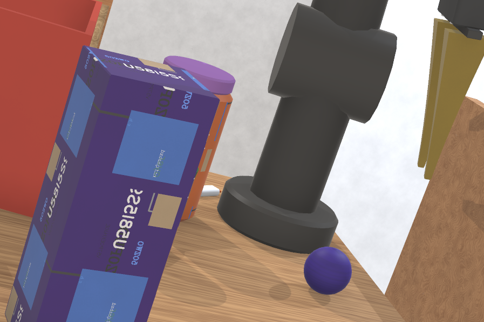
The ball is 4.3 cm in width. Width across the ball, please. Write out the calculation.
Real size = 4.3 cm, as given
Answer: 4.3 cm
